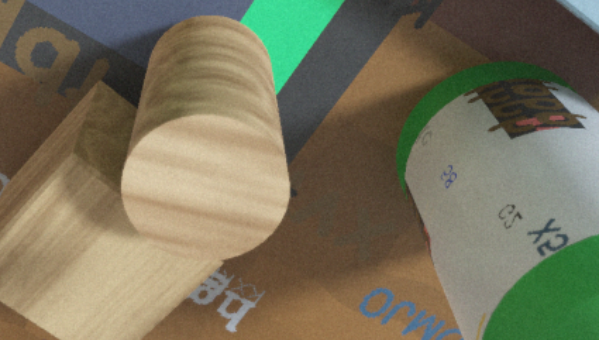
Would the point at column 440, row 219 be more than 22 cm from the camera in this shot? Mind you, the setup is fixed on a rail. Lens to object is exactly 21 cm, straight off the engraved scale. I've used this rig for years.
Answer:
Nope
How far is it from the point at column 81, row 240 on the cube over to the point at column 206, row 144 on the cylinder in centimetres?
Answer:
6
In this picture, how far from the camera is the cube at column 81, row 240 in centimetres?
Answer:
20
